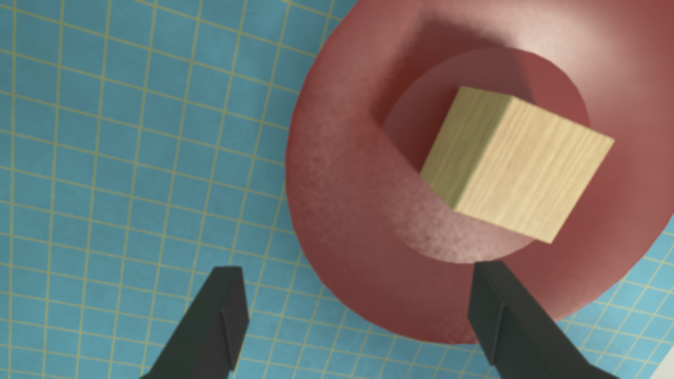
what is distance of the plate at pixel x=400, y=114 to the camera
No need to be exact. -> 7 inches
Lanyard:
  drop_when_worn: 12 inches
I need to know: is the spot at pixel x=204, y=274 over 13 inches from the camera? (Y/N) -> N
